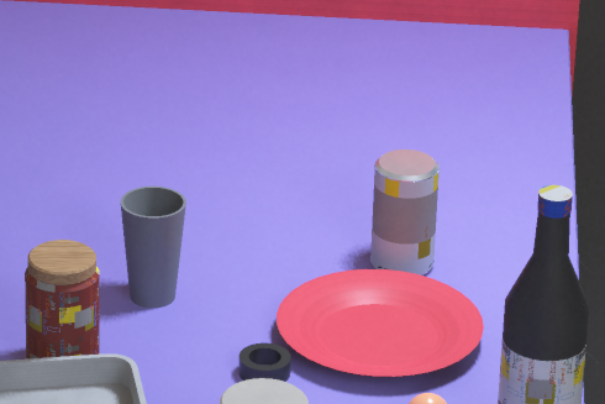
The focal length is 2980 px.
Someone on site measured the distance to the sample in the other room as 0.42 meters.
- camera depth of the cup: 3 meters
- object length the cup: 0.12 meters
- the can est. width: 0.06 meters
